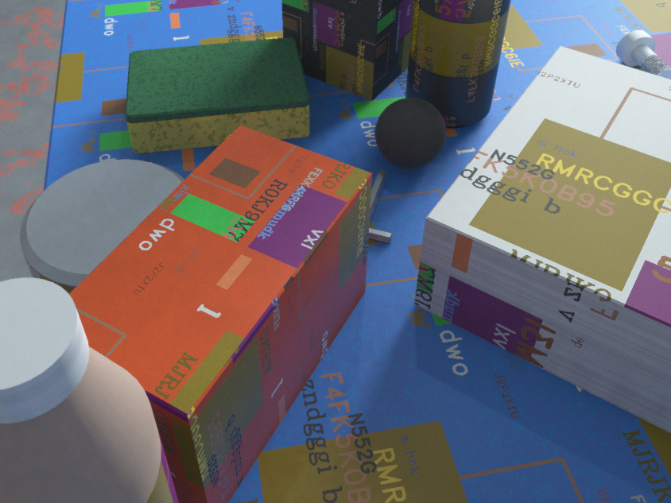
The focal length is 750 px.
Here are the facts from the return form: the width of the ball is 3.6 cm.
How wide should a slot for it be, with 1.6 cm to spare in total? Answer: 5.2 cm
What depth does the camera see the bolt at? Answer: About 46.1 cm
